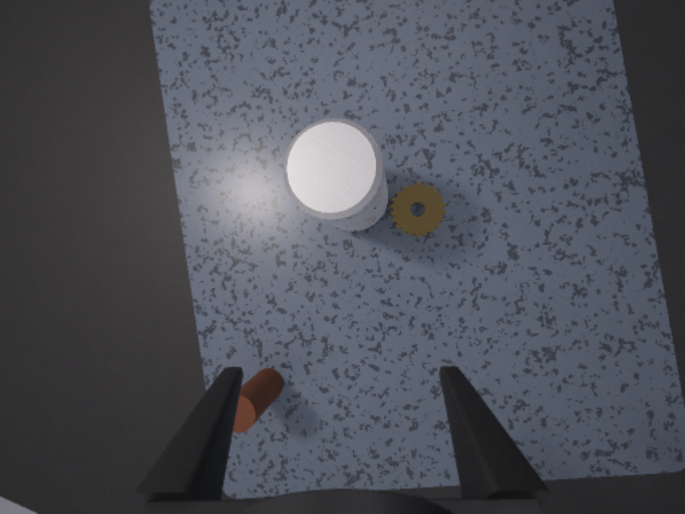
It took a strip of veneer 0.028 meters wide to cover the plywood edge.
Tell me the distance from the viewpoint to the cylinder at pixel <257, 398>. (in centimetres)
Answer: 30.7 centimeters from the camera.
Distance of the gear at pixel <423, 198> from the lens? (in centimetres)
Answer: I'd say 33.7 centimeters.
